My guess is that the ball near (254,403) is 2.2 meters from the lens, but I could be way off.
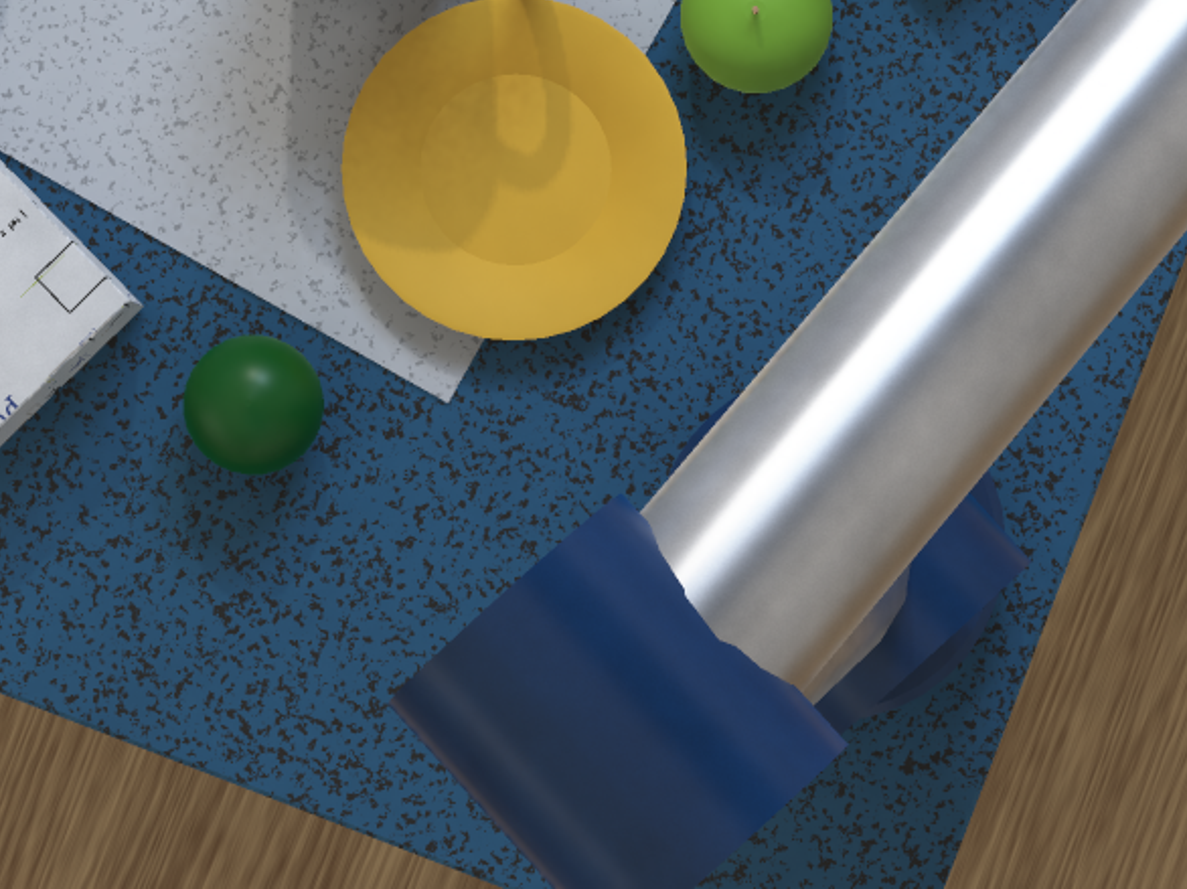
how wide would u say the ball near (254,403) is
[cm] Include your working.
Distance: about 293.7 cm
Edges: (183, 403), (323, 403)
Apparent span = 323 - 183 = 140 px
Focal length: about 7310 px
Physical span = distance * apparent span / focal length = 293.7 * 140 / 7310 = 5.6 cm
